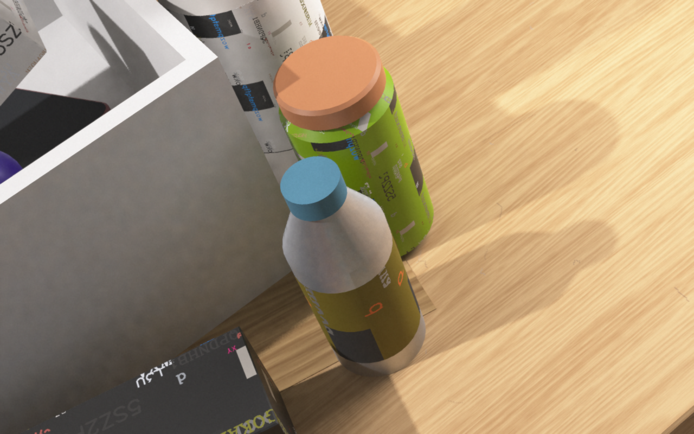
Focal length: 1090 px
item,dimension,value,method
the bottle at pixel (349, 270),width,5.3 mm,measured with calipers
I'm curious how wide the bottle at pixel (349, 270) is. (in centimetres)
I think there's been a mix-up: it looks like 5.3cm, not 5.3 mm.
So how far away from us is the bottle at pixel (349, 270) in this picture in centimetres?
53.5cm.
